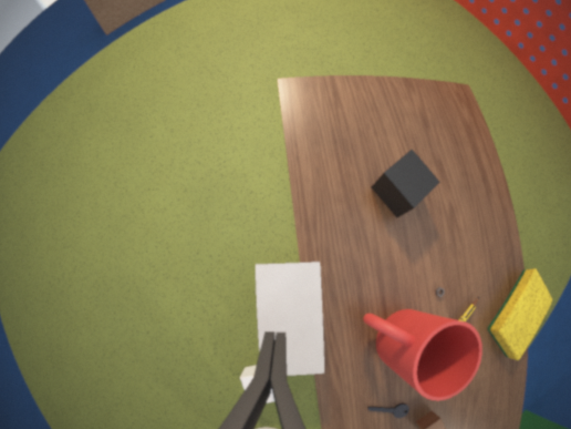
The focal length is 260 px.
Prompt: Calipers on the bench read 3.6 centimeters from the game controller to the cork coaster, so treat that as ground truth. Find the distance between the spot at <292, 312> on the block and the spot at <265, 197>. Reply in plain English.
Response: The Euclidean distance from the spot at <292, 312> on the block to the spot at <265, 197> measures 13.1 centimeters.

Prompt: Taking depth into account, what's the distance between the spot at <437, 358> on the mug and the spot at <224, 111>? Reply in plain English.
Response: The segment joining the spot at <437, 358> on the mug and the spot at <224, 111> has a length of 37.2 centimeters.

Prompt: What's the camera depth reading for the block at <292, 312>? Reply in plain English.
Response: Relative to the camera, the block at <292, 312> sits at a depth of 19.1 centimeters.

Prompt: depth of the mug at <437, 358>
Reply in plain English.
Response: The mug at <437, 358> is at a depth of 20.6 centimeters.

